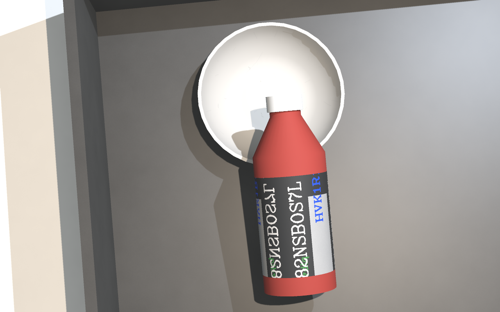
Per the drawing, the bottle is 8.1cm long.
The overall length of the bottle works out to 8.1cm.
